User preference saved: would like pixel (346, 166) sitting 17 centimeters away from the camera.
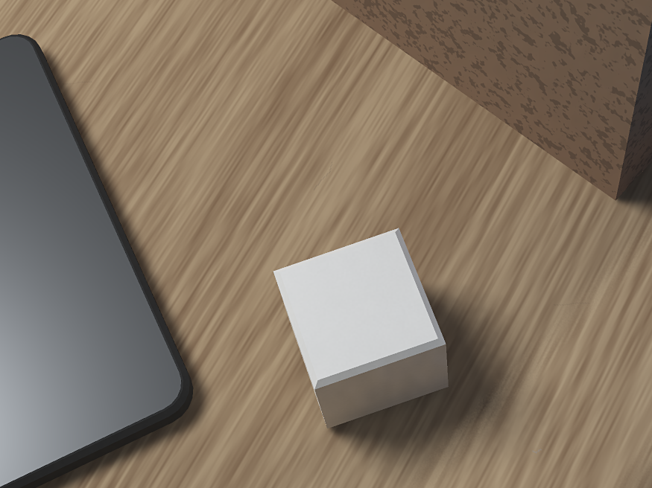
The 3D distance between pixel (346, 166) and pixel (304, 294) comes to 6.6 centimeters.
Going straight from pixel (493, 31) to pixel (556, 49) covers 2.3 centimeters.
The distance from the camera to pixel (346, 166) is 39.2 centimeters.
